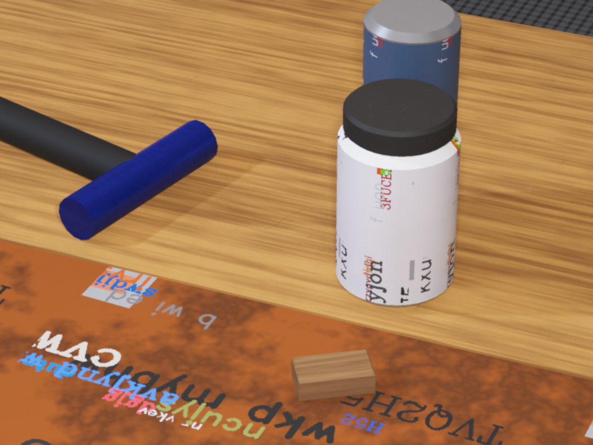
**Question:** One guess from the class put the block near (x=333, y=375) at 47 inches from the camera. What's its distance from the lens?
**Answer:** 38.3 inches.

